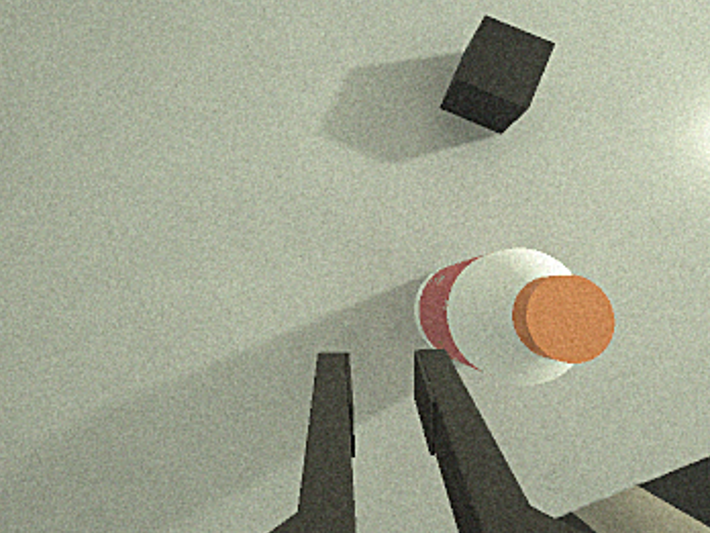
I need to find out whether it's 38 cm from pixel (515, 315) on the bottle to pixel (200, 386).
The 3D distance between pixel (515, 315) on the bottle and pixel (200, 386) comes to 19.6 cm.
